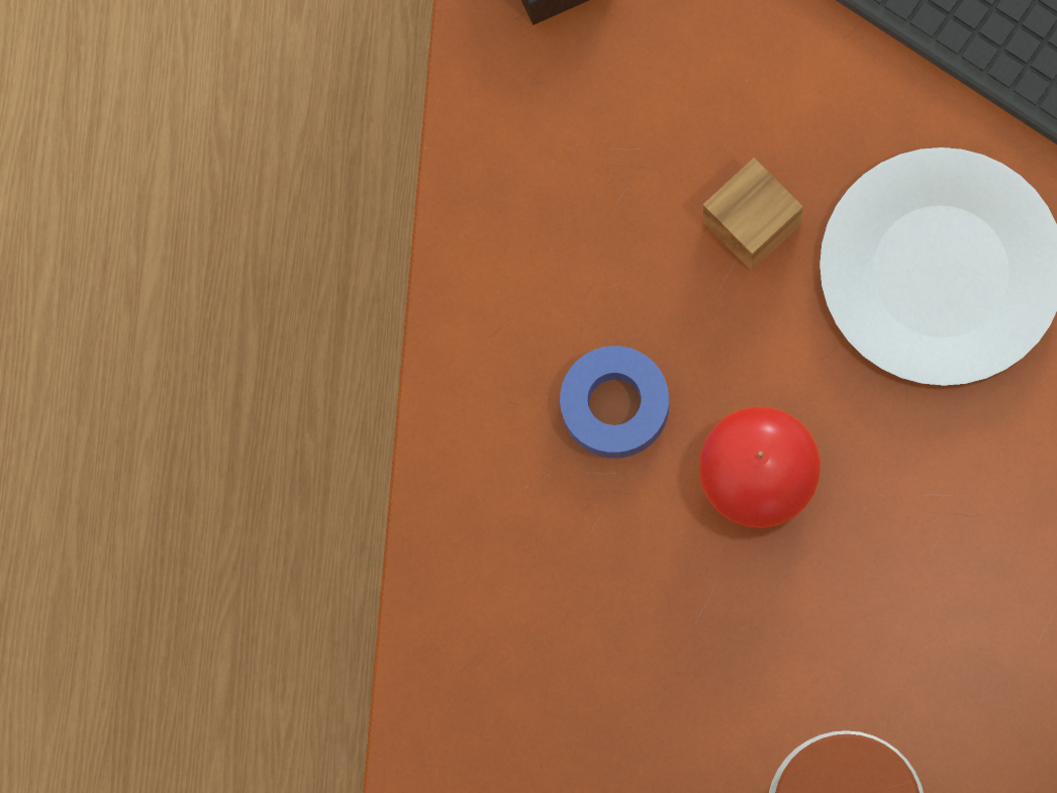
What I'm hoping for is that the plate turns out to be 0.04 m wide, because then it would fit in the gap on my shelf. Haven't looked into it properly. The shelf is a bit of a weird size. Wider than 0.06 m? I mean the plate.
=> yes
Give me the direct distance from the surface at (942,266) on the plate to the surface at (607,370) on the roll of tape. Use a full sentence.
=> A string stretched from the surface at (942,266) on the plate to the surface at (607,370) on the roll of tape would measure 0.21 m.
